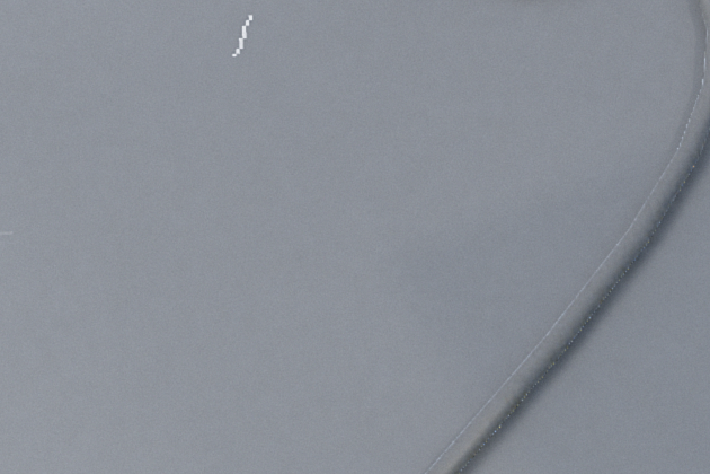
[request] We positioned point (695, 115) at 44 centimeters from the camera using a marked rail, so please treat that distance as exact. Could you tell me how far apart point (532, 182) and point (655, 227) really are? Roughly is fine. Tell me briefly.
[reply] I get 2 centimeters.
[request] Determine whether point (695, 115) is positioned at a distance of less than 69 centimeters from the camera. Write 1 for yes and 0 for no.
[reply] 1
